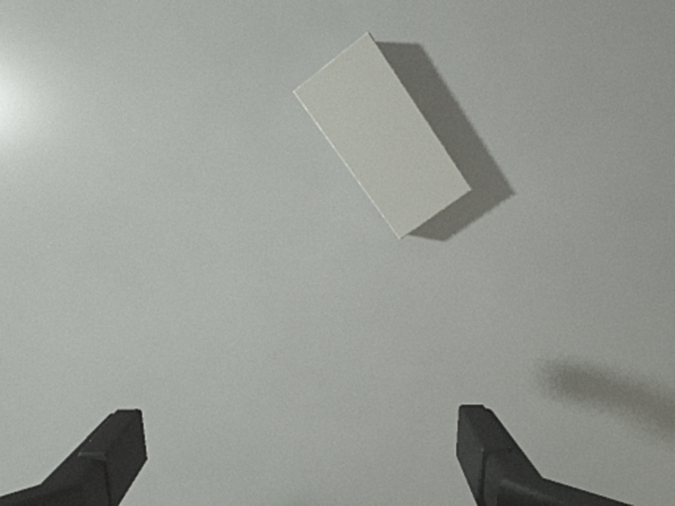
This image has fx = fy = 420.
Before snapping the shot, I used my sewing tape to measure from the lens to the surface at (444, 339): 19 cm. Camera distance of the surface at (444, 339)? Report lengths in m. 0.19 m.
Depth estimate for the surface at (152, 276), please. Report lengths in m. 0.184 m.
